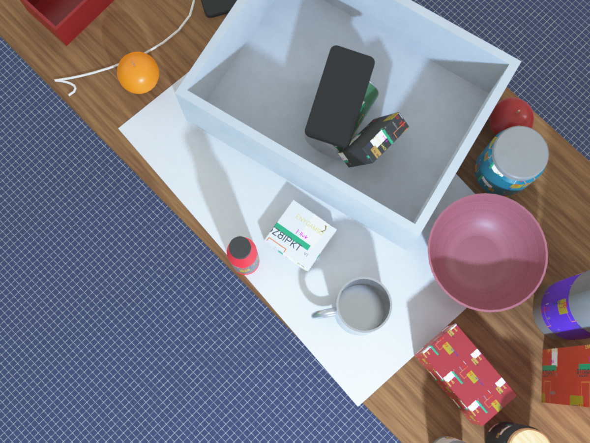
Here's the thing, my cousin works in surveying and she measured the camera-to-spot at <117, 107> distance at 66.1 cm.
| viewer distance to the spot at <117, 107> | 66.1 cm |
